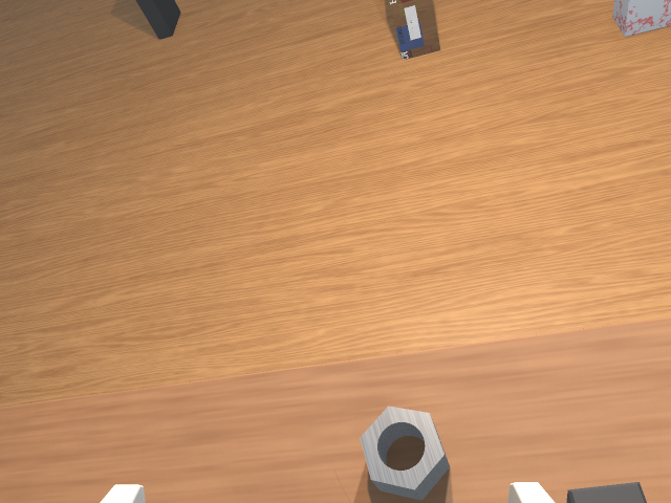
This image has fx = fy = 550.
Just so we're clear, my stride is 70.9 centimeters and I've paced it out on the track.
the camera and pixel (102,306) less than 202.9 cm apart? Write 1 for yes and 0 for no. 1
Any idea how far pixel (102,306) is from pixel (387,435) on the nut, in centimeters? Roughly 146.5 cm in a straight line.
